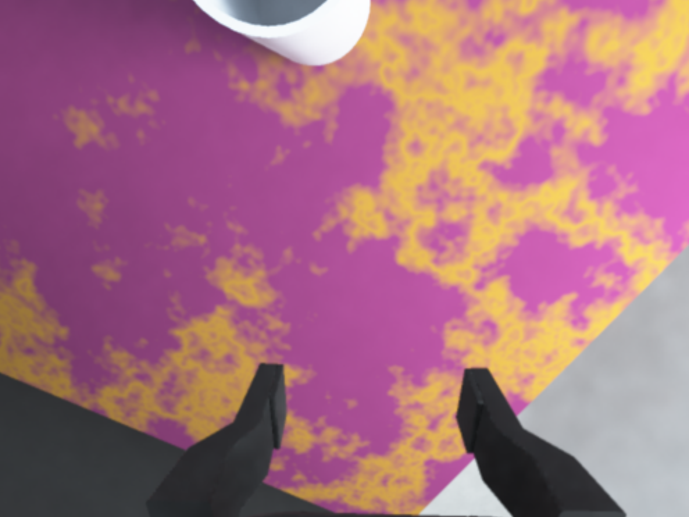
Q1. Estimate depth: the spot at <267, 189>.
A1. about 0.261m

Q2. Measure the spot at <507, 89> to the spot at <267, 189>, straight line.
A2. about 0.165m

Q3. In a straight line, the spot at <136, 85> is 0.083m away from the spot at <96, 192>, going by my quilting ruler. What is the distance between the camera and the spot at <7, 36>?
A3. about 0.237m

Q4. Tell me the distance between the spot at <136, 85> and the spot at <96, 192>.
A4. 0.083m

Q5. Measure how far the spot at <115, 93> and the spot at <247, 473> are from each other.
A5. about 0.249m

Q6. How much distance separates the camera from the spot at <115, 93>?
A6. about 0.246m

